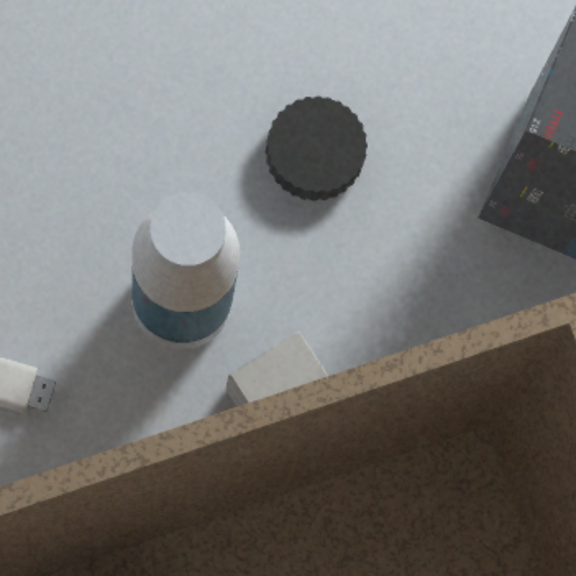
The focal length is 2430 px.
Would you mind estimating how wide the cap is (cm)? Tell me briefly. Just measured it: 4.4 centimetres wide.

Based on your figure, 4.4 centimetres.

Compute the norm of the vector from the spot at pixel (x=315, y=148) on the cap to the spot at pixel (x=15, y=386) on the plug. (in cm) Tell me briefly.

I get 17.4 centimetres.

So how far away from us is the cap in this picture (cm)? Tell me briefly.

Depth: 110.7 centimetres.

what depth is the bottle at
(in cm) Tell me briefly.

98.3 centimetres.

